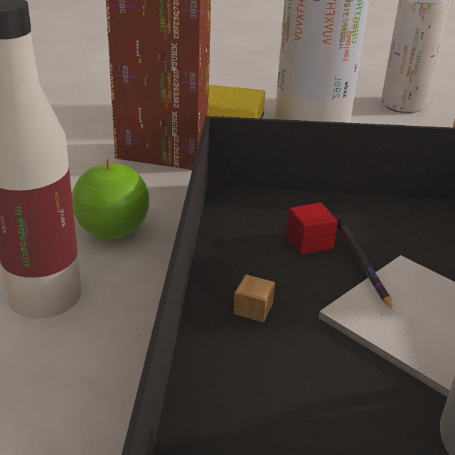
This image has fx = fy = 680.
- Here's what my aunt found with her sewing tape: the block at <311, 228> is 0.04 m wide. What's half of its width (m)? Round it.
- 0.02 m
